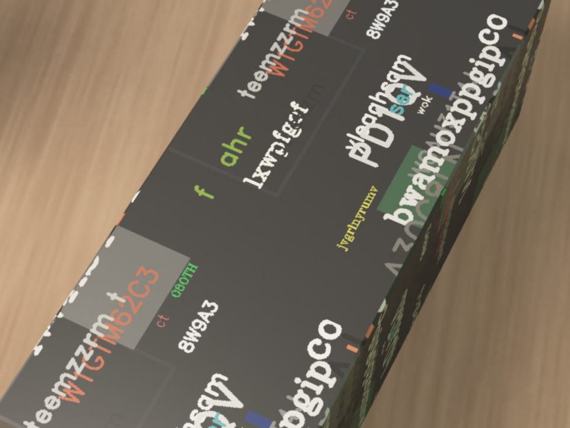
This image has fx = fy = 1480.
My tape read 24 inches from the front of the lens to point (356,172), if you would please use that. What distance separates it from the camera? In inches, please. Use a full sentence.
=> The distance between the lens and point (356,172) is 24 inches.
